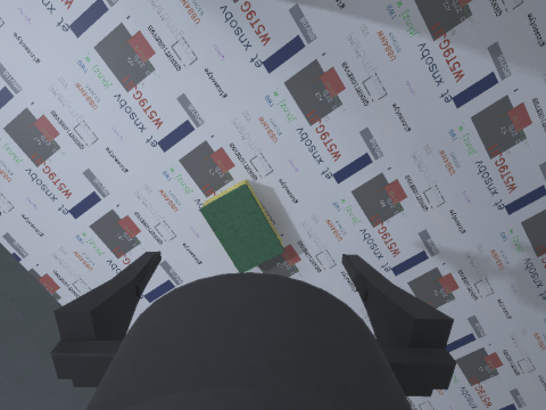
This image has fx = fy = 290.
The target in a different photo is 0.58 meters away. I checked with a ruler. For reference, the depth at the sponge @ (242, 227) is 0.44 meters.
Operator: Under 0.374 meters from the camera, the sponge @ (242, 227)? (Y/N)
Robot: N
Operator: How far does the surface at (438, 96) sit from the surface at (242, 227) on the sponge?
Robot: Measured in 3D, the distance from the surface at (242, 227) on the sponge to the surface at (438, 96) is 0.342 meters.
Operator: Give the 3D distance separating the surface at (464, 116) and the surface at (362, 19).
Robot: The vector from the surface at (464, 116) to the surface at (362, 19) has a length of 0.206 meters.
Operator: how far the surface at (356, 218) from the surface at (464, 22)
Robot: Straight-line distance, the surface at (356, 218) to the surface at (464, 22): 0.303 meters.
